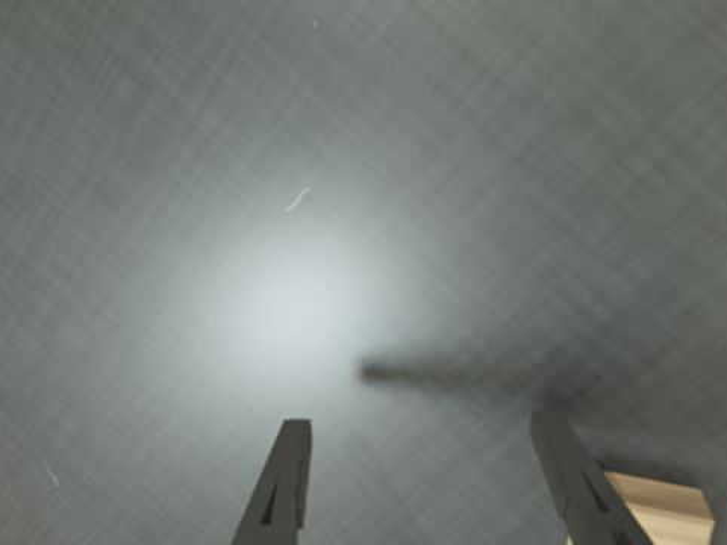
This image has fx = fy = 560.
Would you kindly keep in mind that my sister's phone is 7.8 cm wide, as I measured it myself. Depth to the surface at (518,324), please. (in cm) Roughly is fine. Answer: It's 12 cm away.
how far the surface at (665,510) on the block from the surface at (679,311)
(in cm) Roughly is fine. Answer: About 4 cm.
